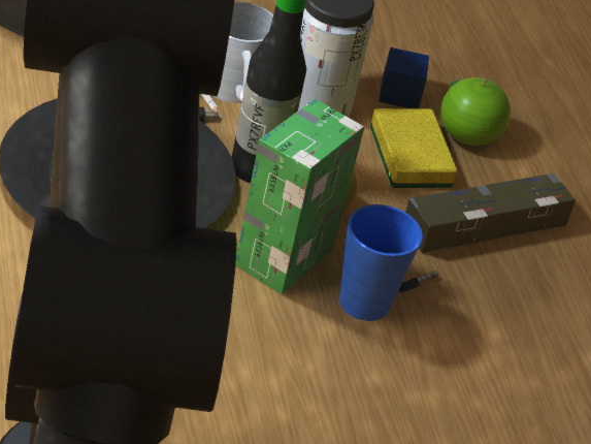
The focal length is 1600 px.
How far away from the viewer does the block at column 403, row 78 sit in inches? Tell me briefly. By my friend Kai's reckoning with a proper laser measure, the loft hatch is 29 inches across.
I'd estimate 72.7 inches.
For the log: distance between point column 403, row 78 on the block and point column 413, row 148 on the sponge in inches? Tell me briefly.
I'd say 4.3 inches.
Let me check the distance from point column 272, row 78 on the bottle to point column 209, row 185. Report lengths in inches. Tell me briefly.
Just about 5.5 inches.
